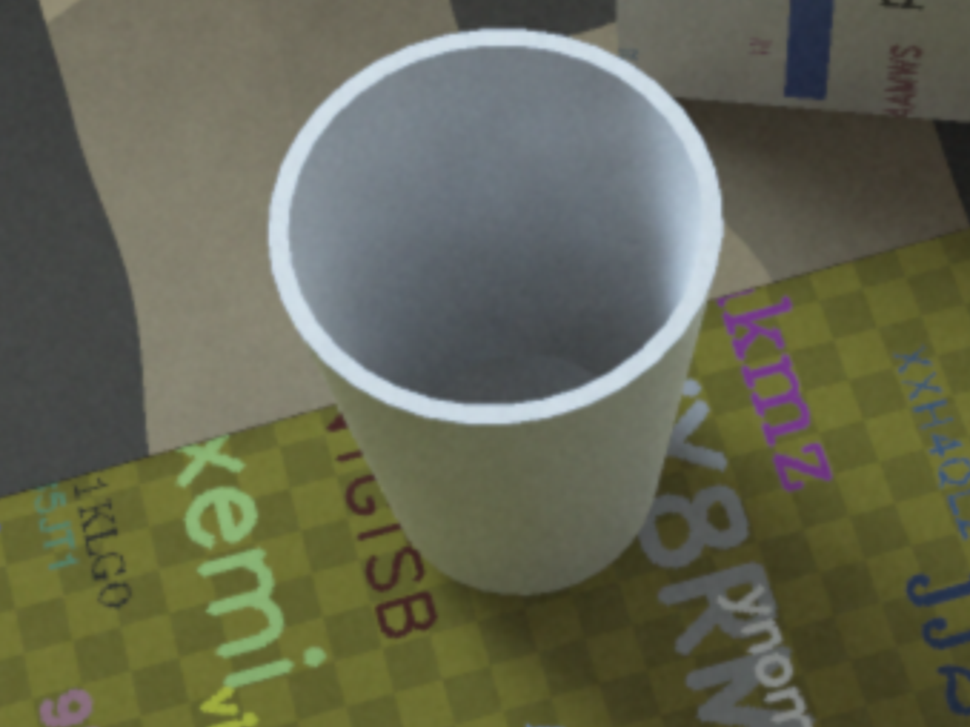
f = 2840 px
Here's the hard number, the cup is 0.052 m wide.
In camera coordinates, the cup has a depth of 0.396 m.
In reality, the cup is 0.052 m wide.
